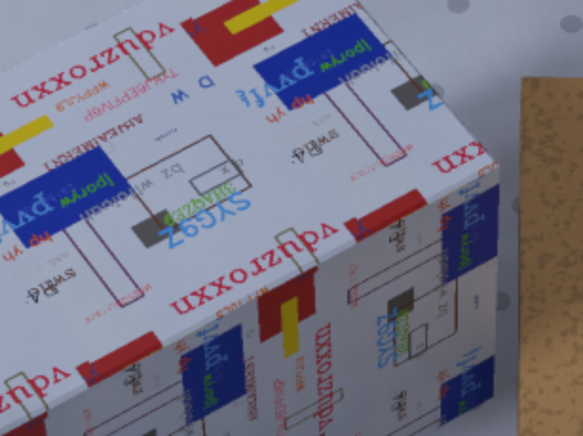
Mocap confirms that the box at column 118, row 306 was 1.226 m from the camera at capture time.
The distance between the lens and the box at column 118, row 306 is 1.226 m.
